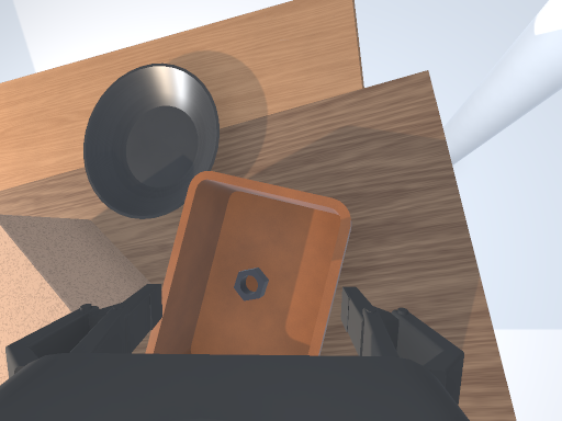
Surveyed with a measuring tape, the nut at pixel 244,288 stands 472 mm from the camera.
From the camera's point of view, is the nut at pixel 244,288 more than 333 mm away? Yes.
